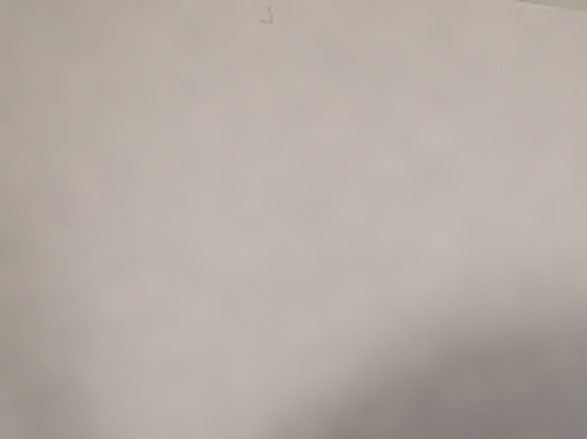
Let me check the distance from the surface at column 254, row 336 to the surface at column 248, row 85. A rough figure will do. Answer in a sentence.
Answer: The distance from the surface at column 254, row 336 to the surface at column 248, row 85 is 4 cm.
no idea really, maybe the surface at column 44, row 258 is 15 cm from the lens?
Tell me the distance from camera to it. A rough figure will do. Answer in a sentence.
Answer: The distance from the camera to the surface at column 44, row 258 is 14 cm.
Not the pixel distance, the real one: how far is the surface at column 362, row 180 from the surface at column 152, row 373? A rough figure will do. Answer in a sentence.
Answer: The segment joining the surface at column 362, row 180 and the surface at column 152, row 373 has a length of 4 cm.
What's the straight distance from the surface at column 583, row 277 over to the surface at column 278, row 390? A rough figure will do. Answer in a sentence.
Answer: The 3D distance between the surface at column 583, row 277 and the surface at column 278, row 390 comes to 5 cm.
